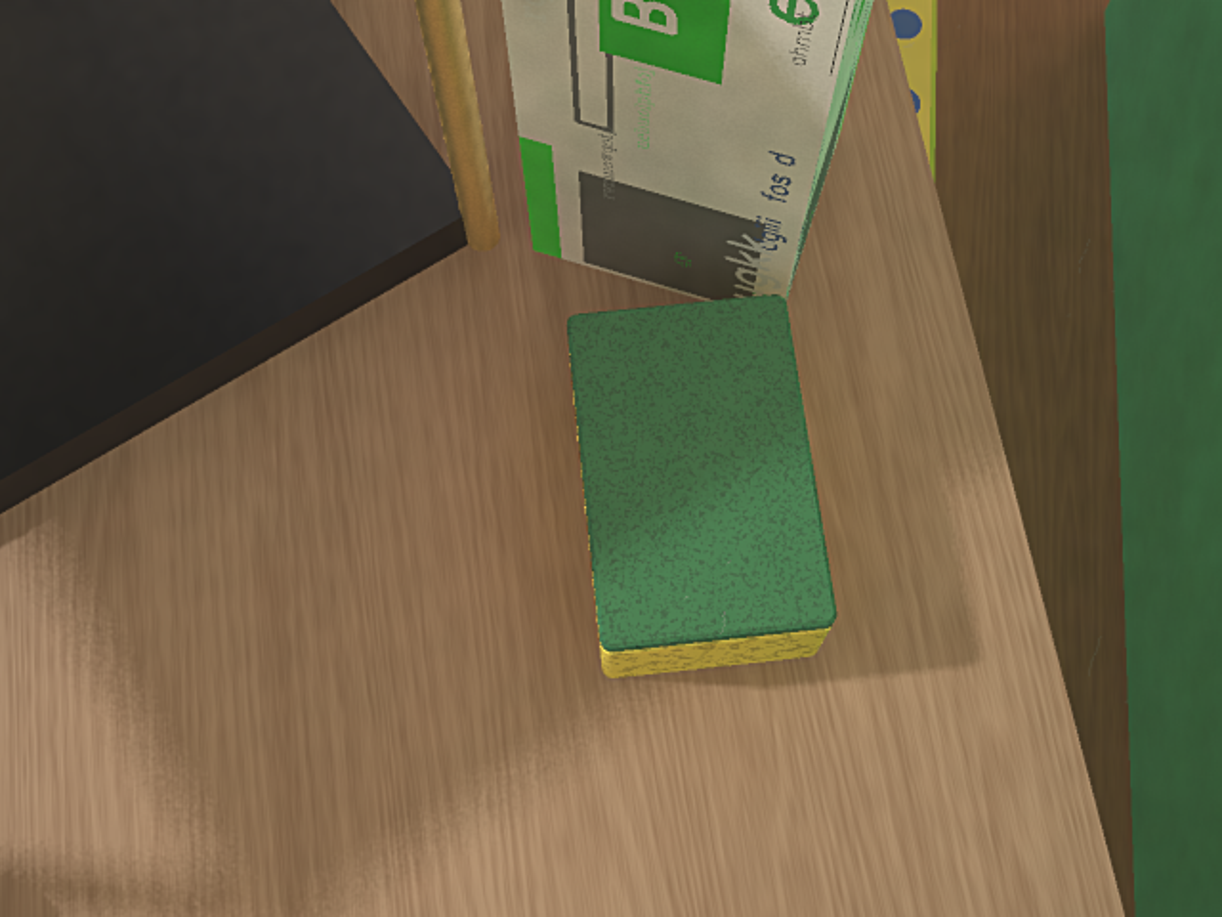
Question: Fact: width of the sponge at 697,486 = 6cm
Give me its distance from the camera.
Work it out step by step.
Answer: Real span = 6.0 cm (as stated)
Edges: (585, 497), (811, 473)
Span in pixels = √((811 - 585)² + (497 - 473)²) = 227 px
Focal length ≈ 1450 px
Depth = focal length · real span / span in pixels = 1450 · 6.0 / 227 = 38.3 cm
